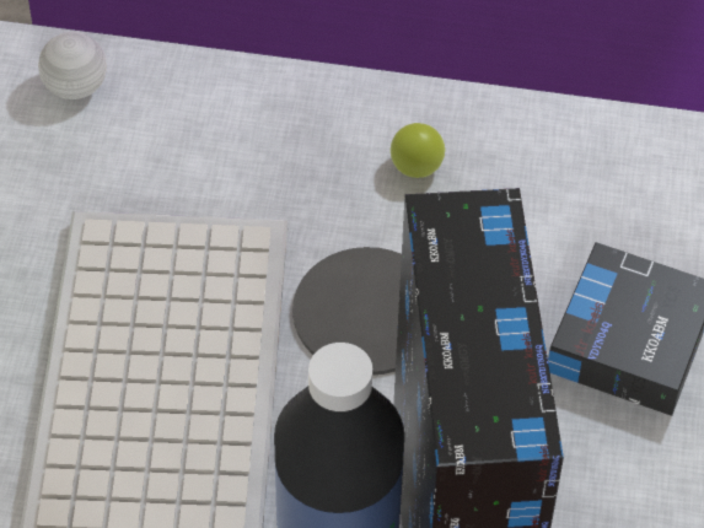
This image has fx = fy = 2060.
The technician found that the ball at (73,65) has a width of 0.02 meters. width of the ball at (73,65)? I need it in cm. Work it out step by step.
Physical size ≈ 2.0 cm (as stated)
Answer: 2.0 cm
